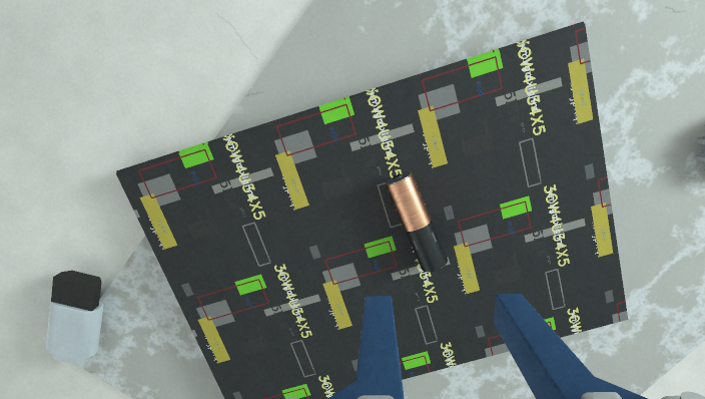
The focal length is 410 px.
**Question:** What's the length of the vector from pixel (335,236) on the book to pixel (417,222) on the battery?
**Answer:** Approx. 4.4 centimetres

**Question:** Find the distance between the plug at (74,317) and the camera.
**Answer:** Approx. 22.6 centimetres

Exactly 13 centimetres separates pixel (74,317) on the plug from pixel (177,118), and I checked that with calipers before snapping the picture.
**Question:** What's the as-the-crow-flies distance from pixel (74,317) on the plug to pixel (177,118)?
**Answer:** 13 centimetres

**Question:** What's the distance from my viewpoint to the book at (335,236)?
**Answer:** Approx. 22.6 centimetres

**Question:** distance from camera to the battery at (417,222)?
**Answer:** Approx. 20.7 centimetres

